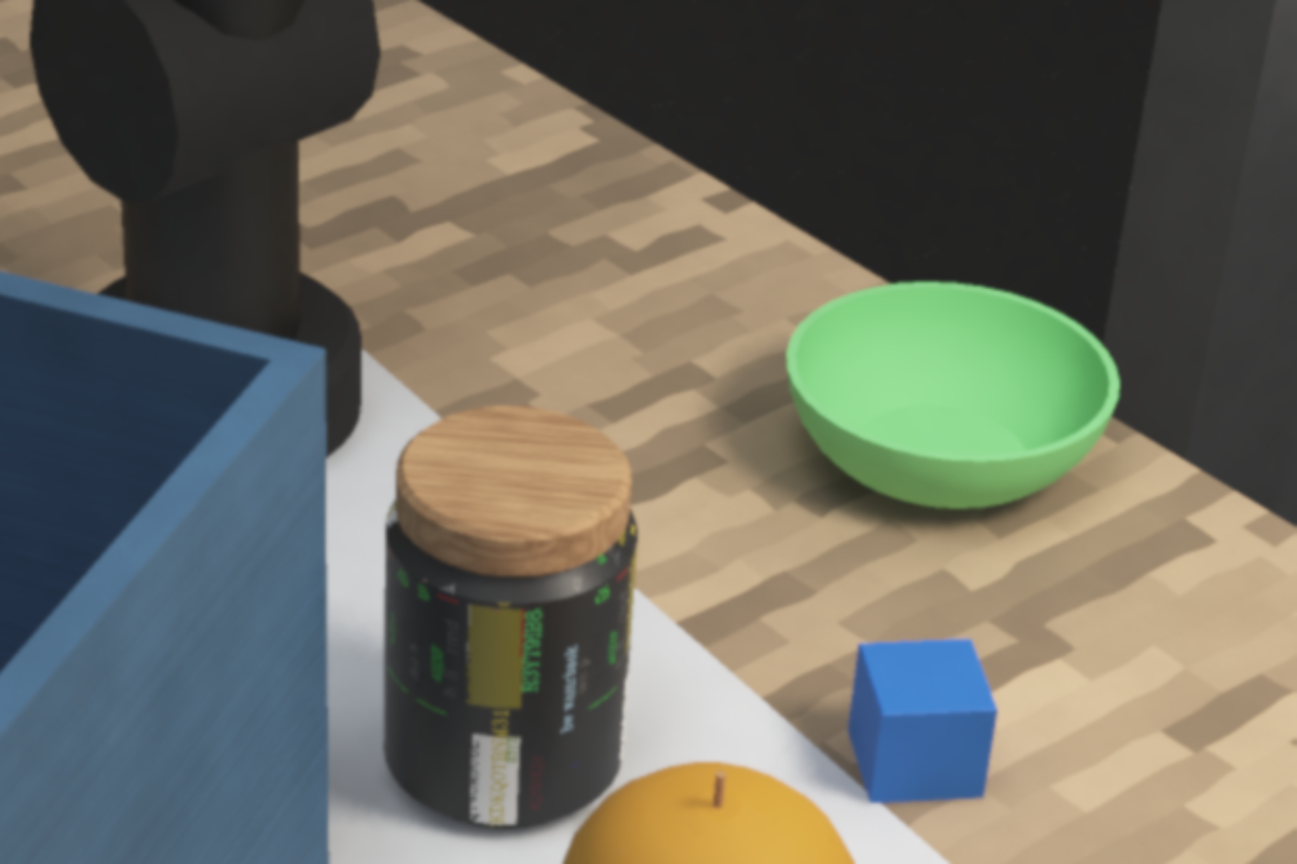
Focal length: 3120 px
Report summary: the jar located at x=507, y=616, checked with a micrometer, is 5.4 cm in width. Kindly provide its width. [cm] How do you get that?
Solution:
Physical span: about 5.4 cm (your figure)
So the width is 5.4 cm.
